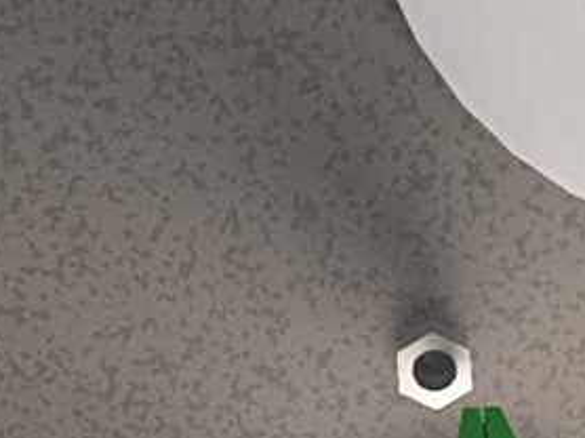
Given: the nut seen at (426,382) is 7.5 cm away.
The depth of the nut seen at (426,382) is 7.5 cm.
